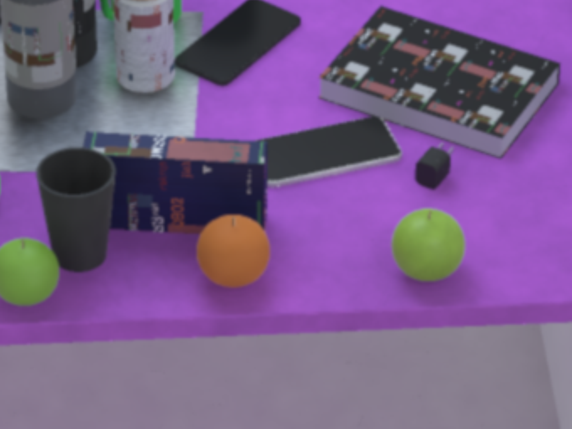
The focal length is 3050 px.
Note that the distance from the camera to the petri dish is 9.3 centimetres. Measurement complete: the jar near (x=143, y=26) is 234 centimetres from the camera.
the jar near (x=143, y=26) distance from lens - 234 centimetres
